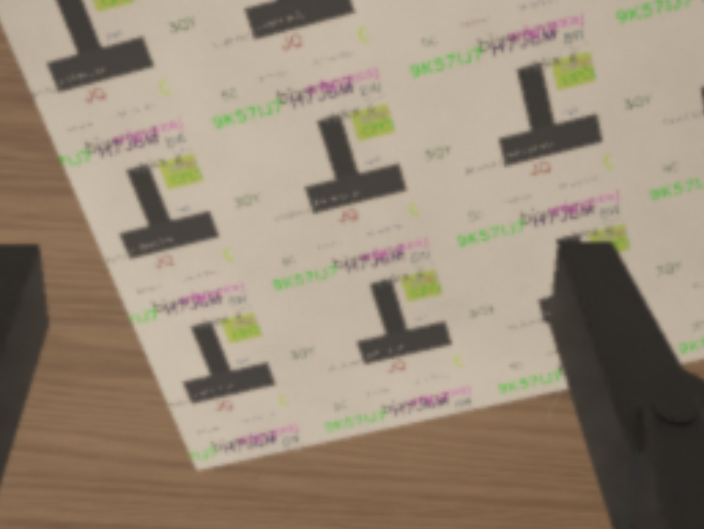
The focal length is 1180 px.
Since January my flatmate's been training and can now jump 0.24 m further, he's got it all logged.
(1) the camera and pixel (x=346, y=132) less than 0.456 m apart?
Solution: yep
